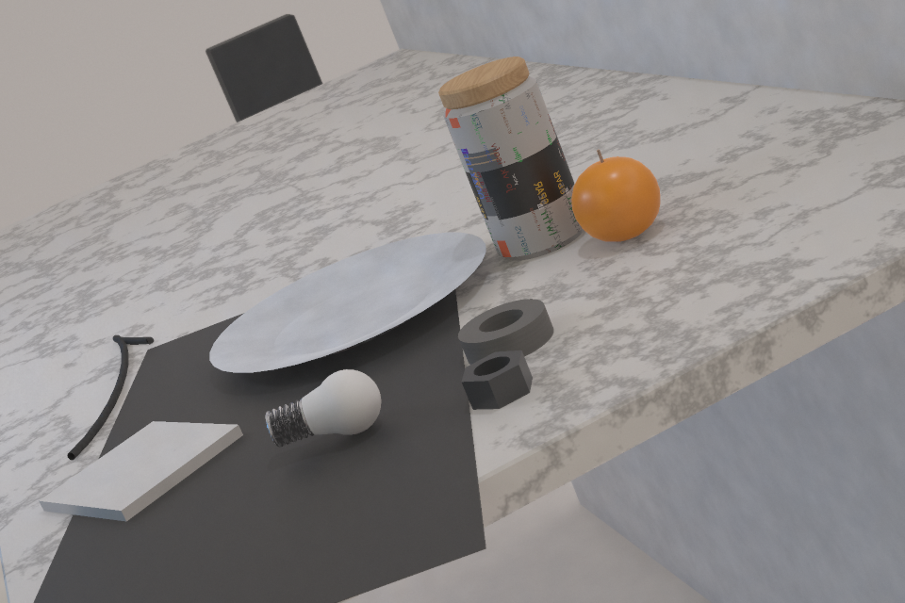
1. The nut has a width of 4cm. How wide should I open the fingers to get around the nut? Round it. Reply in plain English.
4cm
